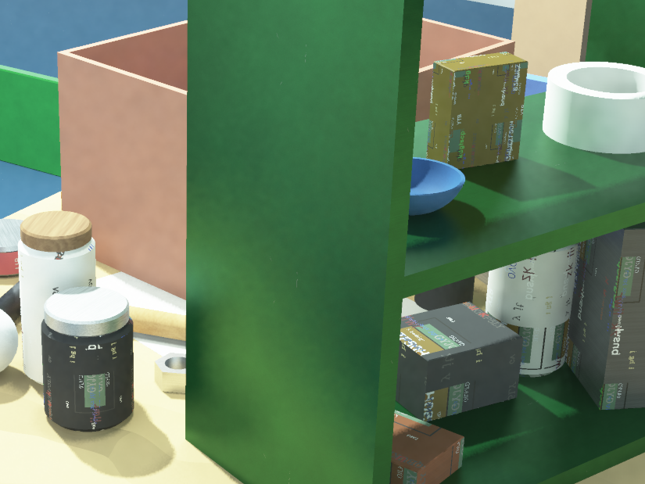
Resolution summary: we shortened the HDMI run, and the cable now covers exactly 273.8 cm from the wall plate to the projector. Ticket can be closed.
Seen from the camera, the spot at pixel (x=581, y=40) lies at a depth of 292.5 cm.
